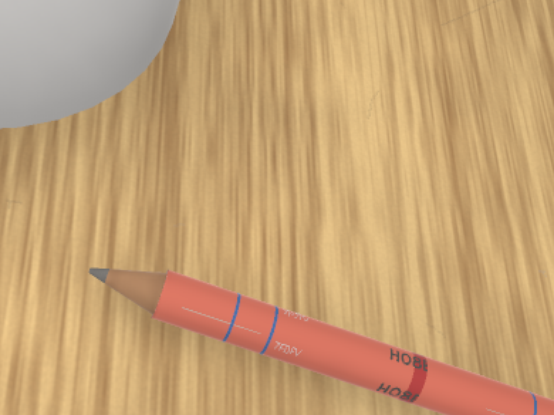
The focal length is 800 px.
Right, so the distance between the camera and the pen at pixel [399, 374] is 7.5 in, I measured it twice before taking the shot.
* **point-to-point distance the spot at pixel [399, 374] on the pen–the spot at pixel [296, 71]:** 3.9 in.
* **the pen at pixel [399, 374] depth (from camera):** 7.5 in.
